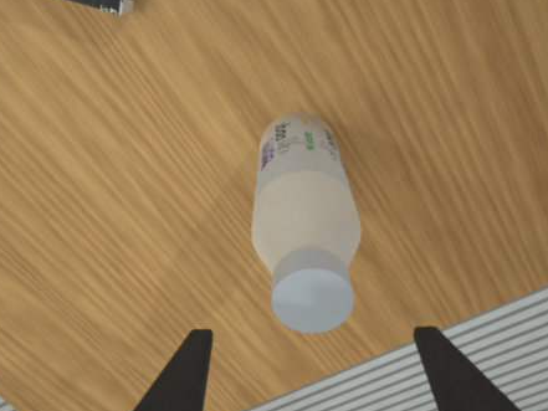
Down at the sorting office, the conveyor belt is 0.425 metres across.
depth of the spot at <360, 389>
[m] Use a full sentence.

The depth of the spot at <360, 389> is 1.733 metres.

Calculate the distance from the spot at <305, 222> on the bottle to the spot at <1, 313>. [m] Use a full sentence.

In the real scene, the spot at <305, 222> on the bottle and the spot at <1, 313> are separated by 0.312 metres, point to point.

